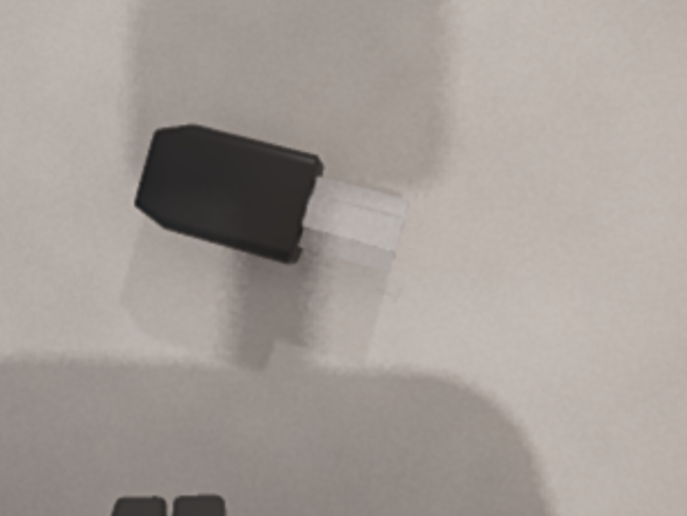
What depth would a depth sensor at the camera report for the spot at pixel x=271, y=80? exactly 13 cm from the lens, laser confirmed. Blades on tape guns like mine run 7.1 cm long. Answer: 13 cm
